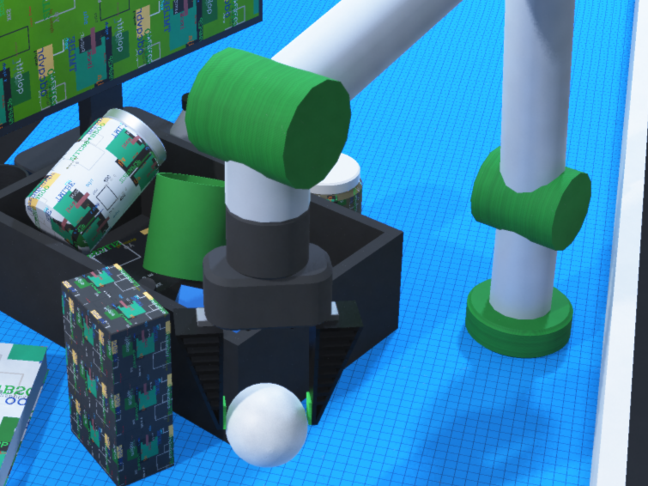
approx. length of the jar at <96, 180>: 156 millimeters
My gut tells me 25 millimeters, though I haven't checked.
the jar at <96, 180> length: 156 millimeters
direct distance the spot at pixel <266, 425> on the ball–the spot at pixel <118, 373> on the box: 175 millimeters
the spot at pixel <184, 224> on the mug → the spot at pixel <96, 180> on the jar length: 103 millimeters
